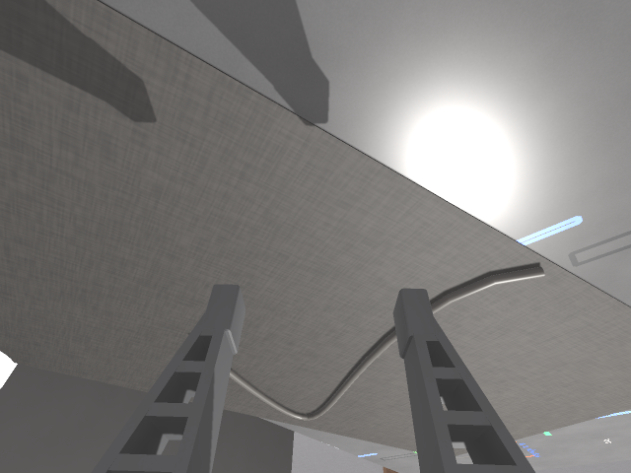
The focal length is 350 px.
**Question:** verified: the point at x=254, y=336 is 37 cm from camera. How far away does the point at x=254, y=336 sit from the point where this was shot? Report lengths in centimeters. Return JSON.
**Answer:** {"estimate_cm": 37}

